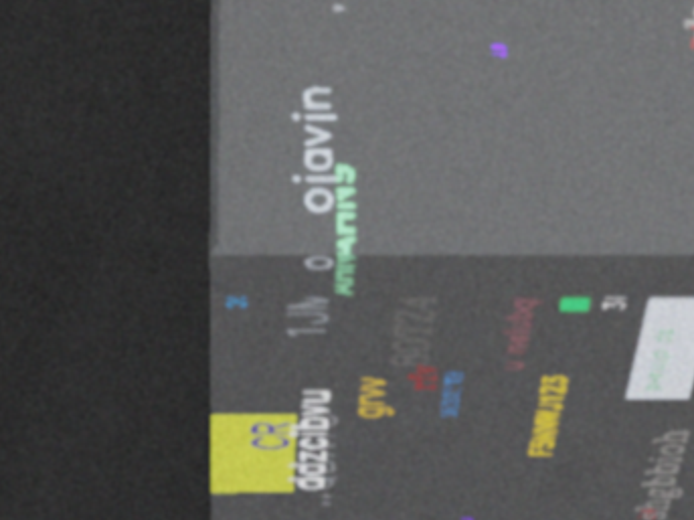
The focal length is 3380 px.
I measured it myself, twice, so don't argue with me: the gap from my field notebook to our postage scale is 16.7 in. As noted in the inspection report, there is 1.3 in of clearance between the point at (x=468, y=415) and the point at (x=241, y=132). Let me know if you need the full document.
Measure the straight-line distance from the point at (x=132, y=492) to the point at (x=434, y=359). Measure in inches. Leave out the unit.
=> 8.3
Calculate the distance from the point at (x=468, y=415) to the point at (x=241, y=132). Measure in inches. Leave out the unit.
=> 1.3
